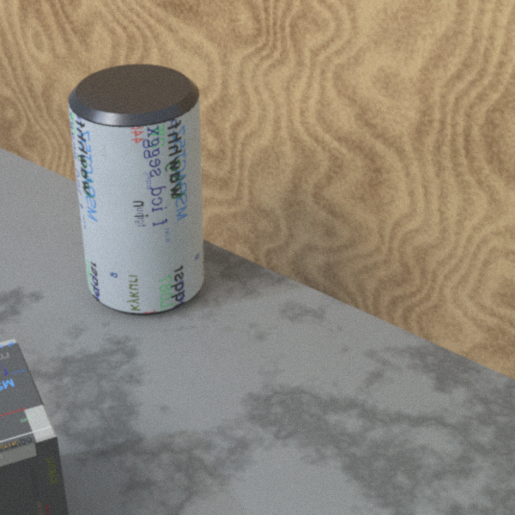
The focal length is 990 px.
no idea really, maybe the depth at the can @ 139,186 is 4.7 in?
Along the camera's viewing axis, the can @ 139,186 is 19.3 in out.
